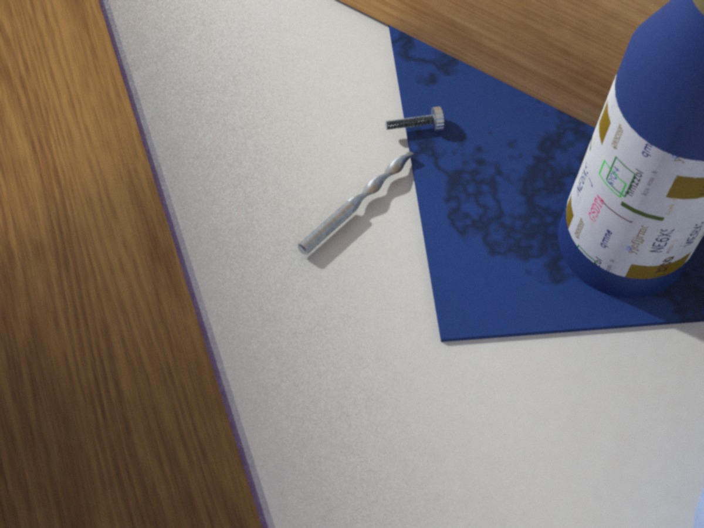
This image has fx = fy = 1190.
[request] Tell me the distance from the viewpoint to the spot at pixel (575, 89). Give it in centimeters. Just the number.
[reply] 47.3
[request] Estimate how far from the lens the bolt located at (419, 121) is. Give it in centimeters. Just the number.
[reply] 47.3
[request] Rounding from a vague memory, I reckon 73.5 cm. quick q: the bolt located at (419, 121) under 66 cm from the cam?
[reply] yes
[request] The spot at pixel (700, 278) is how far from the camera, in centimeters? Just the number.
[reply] 45
